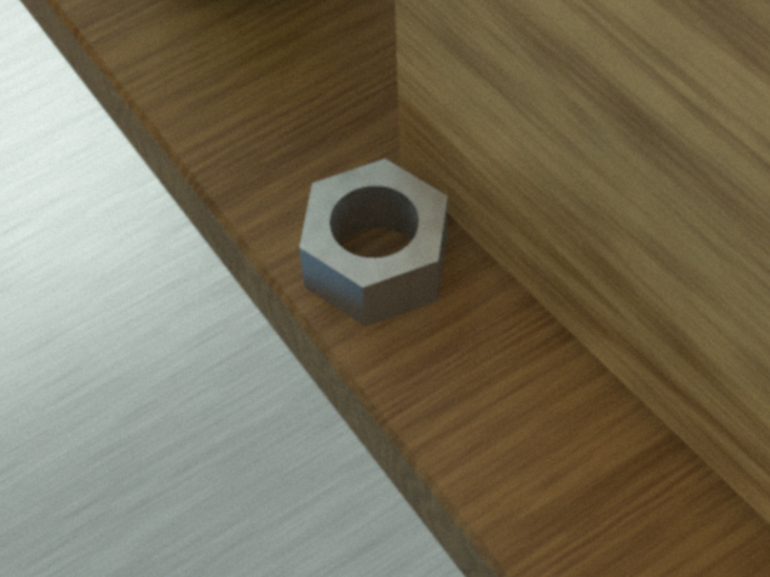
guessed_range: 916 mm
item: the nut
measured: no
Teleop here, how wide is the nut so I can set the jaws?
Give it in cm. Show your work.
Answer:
Distance ≈ 45.8 cm
Endpoints: (303, 232), (444, 252)
Apparent size = √((444 - 303)² + (252 - 232)²) = 142 px
Focal length ≈ 1660 px
Physical size = distance × apparent size / focal length = 45.8 × 142 / 1660 = 3.9 cm
